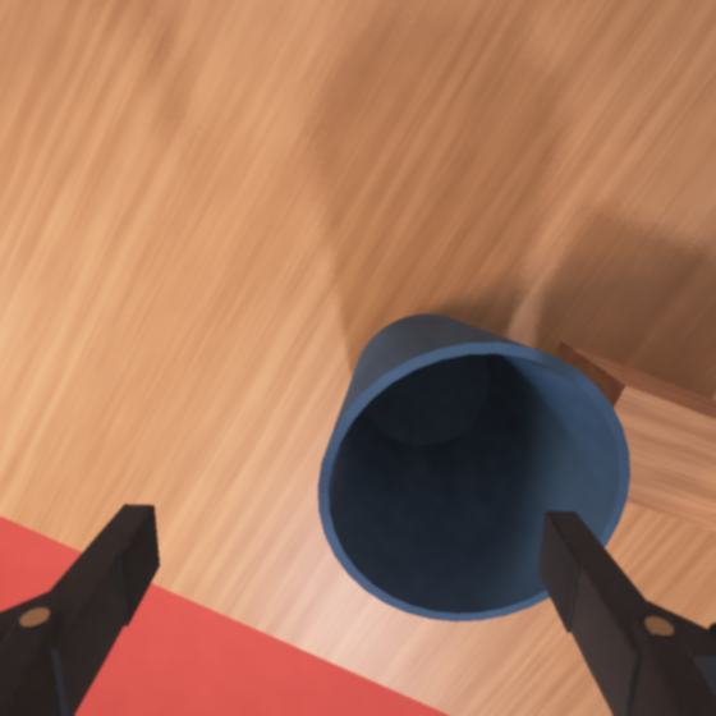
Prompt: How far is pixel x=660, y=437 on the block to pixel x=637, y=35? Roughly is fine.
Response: ~15 cm

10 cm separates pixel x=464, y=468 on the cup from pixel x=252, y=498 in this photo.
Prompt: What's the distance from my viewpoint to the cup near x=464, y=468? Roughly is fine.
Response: ~23 cm

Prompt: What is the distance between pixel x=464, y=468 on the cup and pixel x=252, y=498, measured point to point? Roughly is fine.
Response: 10 cm

